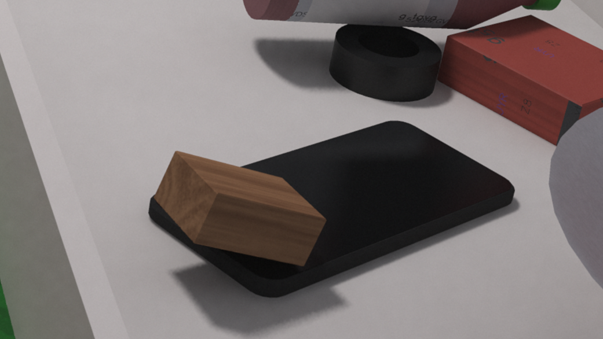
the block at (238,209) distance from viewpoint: 53.4 cm
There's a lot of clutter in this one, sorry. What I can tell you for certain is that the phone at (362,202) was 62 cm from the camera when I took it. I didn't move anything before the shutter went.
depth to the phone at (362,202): 62 cm
